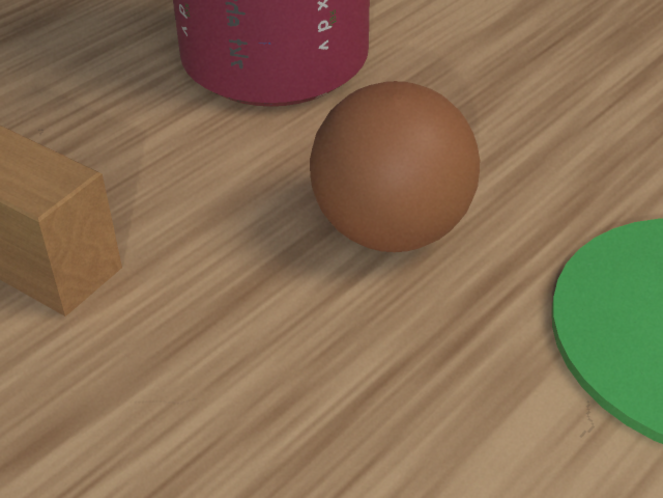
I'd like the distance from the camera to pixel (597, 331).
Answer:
~11.9 in.
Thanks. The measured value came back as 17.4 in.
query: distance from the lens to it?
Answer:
17.4 in.
